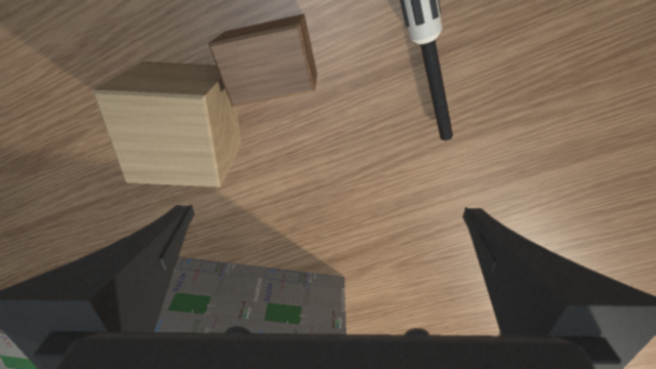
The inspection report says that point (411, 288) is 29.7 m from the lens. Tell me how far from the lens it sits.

It looks closer to 29.7 cm, so I'd double-check that 29.7 m.

